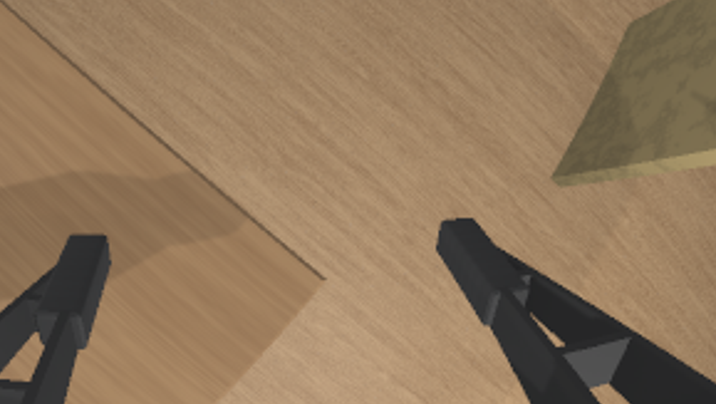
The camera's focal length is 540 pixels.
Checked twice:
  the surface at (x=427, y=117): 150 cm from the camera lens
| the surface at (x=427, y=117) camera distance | 150 cm |
